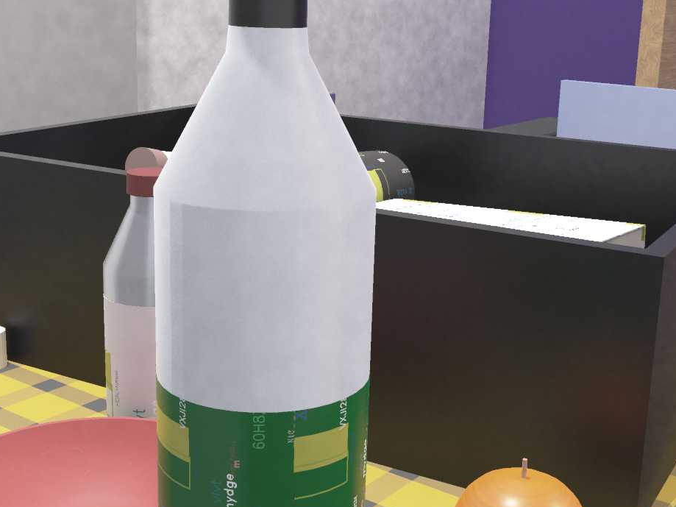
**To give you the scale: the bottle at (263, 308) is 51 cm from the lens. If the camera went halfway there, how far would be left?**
25.5 cm.

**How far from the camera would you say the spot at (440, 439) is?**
89.3 cm.

